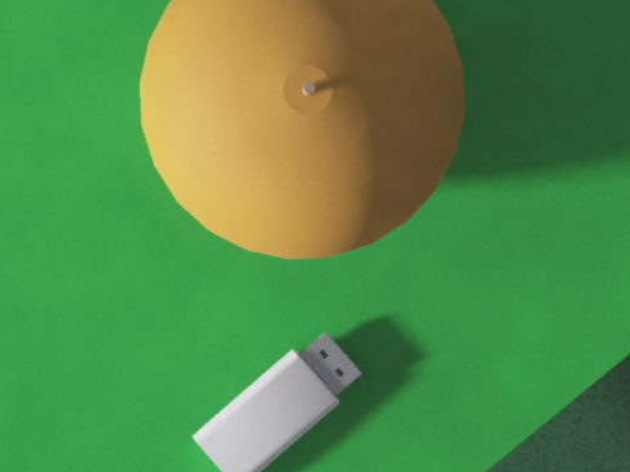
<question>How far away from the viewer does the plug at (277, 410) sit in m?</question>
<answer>0.751 m</answer>
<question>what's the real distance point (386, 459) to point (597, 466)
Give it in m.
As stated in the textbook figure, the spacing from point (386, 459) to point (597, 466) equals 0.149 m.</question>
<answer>0.149 m</answer>
